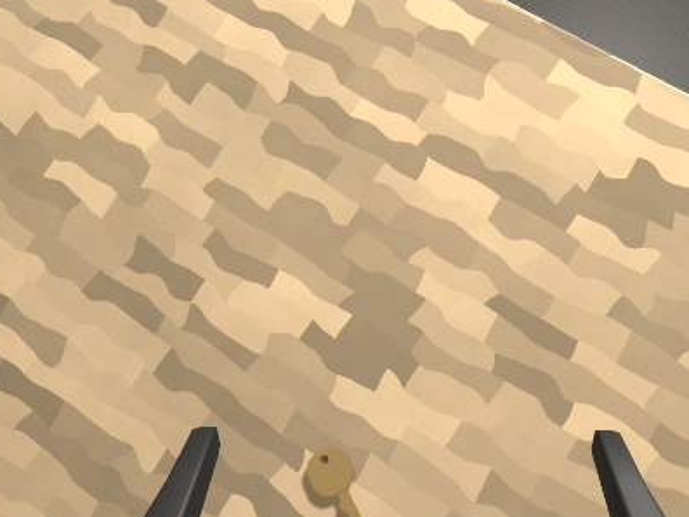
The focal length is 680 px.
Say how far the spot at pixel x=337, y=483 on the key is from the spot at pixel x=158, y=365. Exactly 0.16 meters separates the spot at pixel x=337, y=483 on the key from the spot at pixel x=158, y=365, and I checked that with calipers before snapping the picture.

0.16 meters

